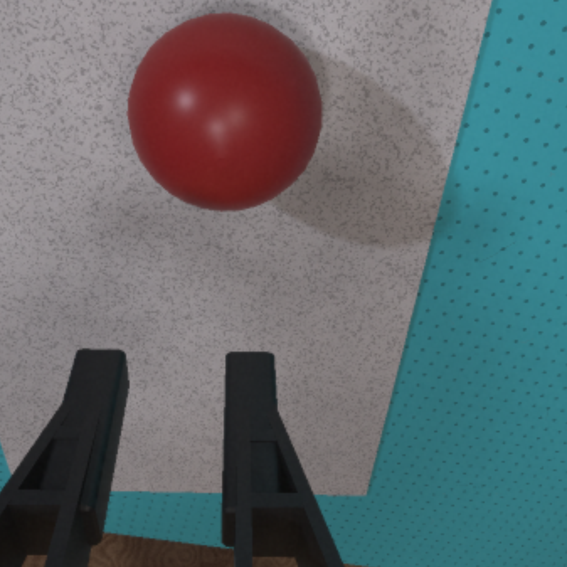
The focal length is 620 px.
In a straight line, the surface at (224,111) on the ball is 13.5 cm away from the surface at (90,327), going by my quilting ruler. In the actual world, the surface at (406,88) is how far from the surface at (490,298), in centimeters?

Straight line: 9.6 cm.

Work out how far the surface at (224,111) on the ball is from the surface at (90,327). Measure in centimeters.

It's 13.5 cm.

